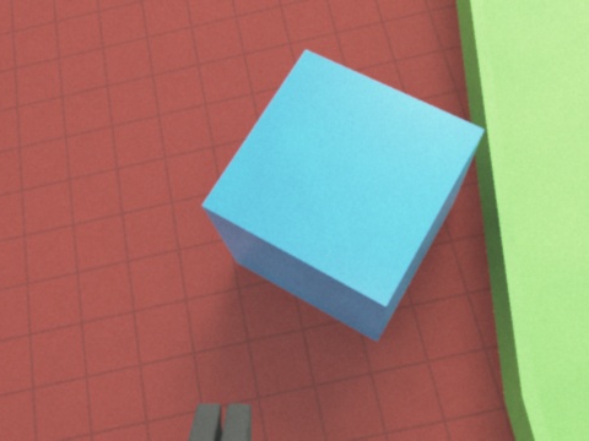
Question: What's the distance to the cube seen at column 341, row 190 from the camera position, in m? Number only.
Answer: 0.152

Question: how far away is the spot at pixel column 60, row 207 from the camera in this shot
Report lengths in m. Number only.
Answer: 0.213

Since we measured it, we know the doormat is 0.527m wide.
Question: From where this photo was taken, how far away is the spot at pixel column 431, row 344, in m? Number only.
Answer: 0.187

